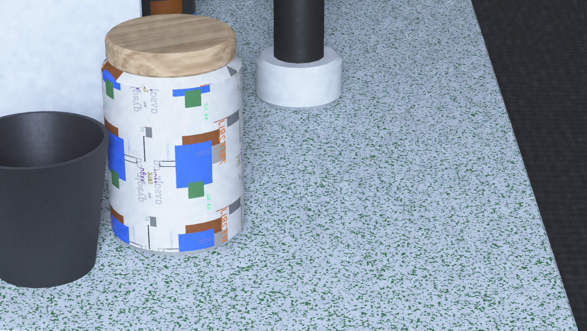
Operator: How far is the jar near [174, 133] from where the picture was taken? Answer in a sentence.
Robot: The depth of the jar near [174, 133] is 75.1 cm.
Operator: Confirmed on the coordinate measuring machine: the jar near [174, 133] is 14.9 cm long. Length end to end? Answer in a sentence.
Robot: The longest visible dimension of the jar near [174, 133] is 14.9 cm.
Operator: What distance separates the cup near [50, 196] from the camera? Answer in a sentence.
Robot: The z-distance from the camera to the cup near [50, 196] is 72.1 cm.
